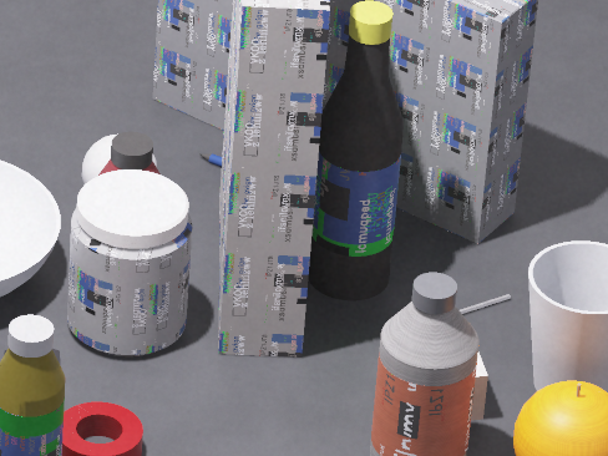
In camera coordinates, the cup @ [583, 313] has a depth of 10.7 feet.
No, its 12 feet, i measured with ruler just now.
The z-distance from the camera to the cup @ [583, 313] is 12 feet.
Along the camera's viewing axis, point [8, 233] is 12.6 feet out.
